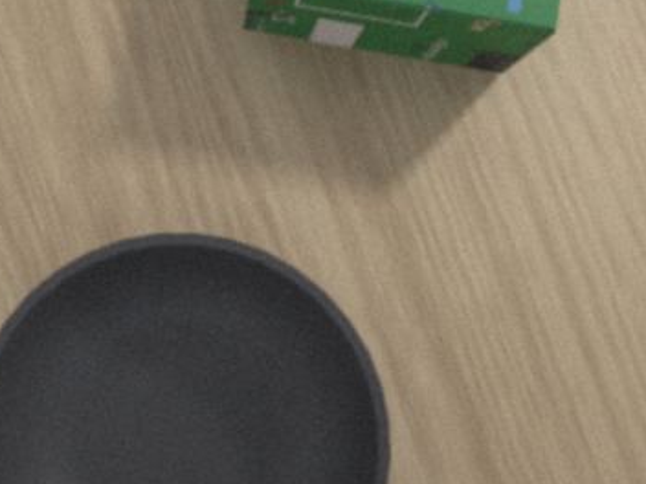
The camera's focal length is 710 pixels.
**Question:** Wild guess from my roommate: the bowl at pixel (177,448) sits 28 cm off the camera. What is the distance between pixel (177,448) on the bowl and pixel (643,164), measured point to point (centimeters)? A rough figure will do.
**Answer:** 16 cm.

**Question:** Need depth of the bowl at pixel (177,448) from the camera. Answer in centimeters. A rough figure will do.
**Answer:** 19 cm.

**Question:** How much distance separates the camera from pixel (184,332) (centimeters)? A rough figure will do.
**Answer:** 19 cm.

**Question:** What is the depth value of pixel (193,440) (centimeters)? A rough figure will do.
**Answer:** 19 cm.

